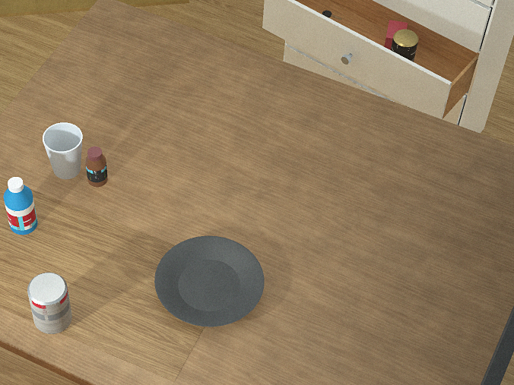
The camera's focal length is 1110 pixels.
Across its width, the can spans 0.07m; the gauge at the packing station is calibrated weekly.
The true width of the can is 0.07m.
